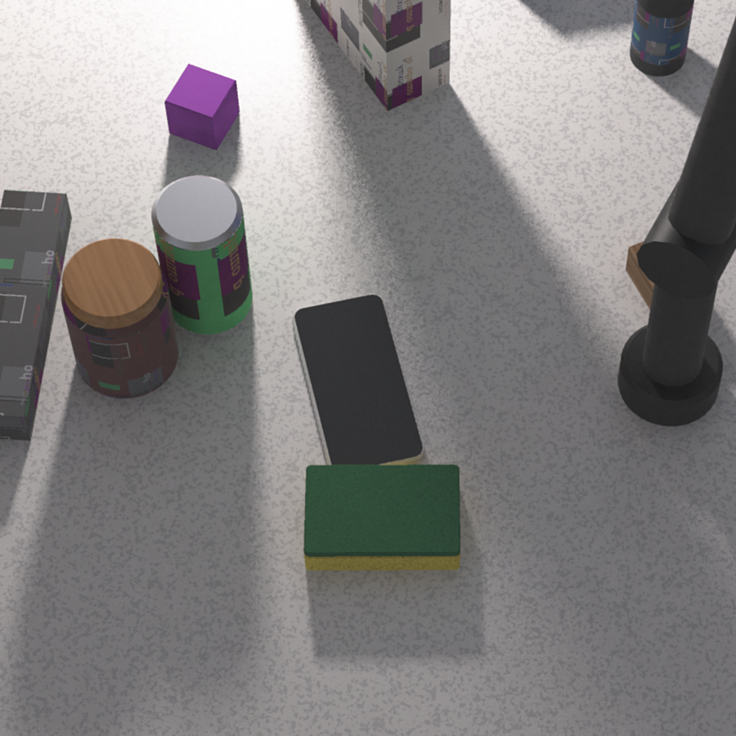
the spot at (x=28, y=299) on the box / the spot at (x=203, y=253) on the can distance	0.16 m
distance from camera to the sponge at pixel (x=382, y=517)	1.63 m
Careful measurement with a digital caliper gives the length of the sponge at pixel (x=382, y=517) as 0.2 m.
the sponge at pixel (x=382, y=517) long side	0.2 m
